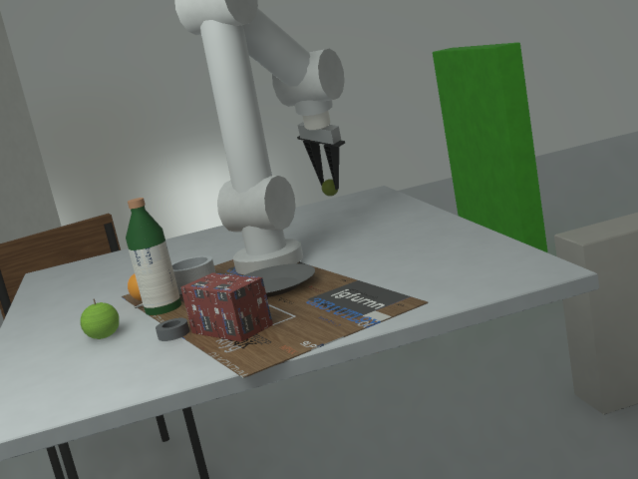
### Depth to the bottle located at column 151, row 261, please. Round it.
1.5 meters

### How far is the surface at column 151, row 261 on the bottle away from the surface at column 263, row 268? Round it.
0.2 meters

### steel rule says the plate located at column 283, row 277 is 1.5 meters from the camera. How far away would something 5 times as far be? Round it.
7.5 meters

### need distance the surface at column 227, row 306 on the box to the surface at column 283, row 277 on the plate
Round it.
0.3 meters

